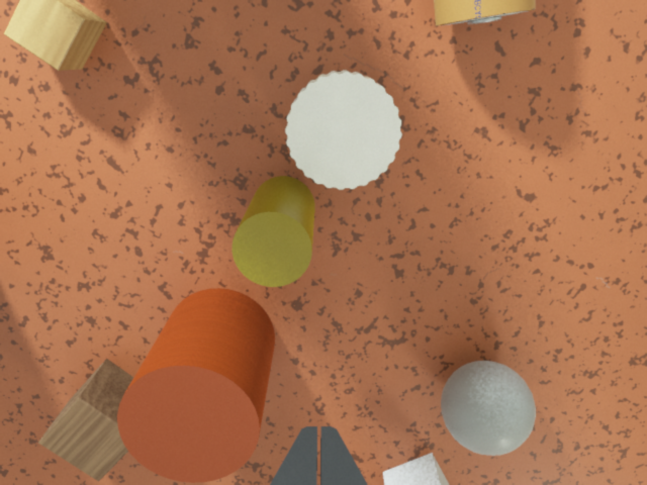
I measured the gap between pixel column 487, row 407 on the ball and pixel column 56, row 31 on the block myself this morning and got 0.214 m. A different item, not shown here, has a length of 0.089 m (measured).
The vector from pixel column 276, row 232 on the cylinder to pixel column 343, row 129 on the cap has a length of 0.048 m.
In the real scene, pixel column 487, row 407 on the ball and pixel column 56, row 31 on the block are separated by 0.214 m, point to point.
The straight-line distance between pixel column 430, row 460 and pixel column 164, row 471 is 0.133 m.
